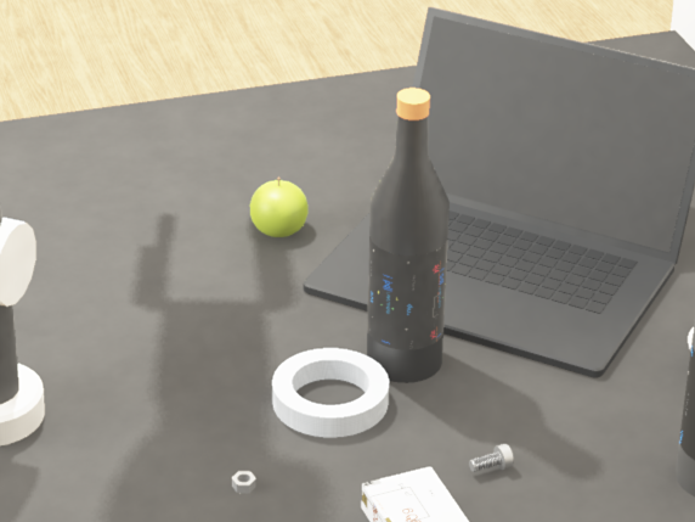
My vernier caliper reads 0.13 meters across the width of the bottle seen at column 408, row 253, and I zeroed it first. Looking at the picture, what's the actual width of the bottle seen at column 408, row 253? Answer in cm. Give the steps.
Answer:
Actual size ≈ 13.0 cm, as given
Answer: 13.0 cm
